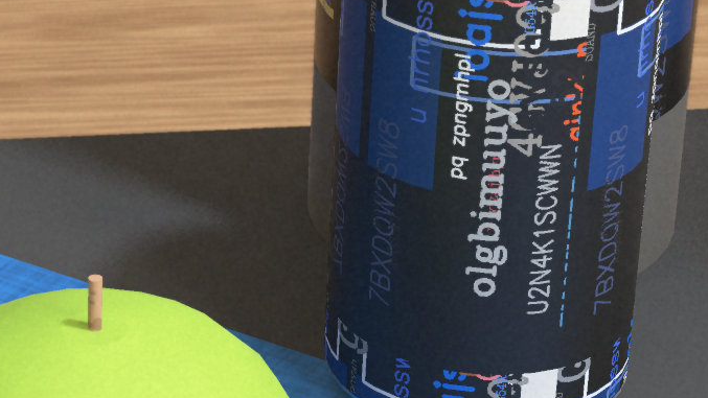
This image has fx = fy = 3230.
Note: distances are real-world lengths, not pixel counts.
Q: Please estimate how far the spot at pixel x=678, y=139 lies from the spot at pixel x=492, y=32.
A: A straight line from the spot at pixel x=678, y=139 to the spot at pixel x=492, y=32 would be 12.8 centimeters long.
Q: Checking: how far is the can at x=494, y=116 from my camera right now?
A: The depth of the can at x=494, y=116 is 64.2 centimeters.
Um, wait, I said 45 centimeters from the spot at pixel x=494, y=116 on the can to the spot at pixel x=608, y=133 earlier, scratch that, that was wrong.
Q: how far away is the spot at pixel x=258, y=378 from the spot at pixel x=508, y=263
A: Going straight from the spot at pixel x=508, y=263 to the spot at pixel x=258, y=378 covers 9.6 centimeters.
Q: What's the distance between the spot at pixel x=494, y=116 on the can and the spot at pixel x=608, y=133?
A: The segment joining the spot at pixel x=494, y=116 on the can and the spot at pixel x=608, y=133 has a length of 2.6 centimeters.
